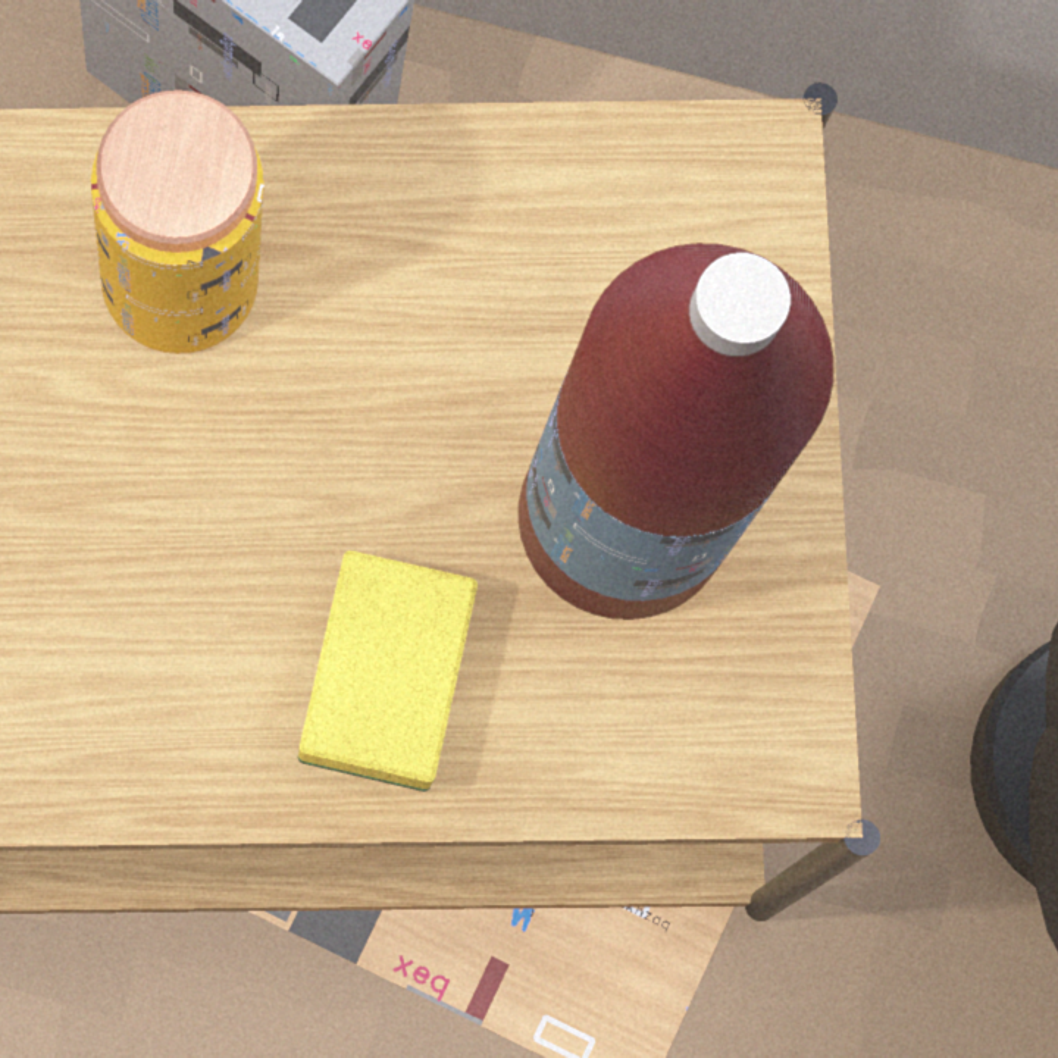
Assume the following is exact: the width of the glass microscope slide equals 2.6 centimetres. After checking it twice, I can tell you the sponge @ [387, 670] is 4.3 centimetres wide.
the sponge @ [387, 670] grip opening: 4.3 centimetres.
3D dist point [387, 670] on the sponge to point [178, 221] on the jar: 16.2 centimetres.
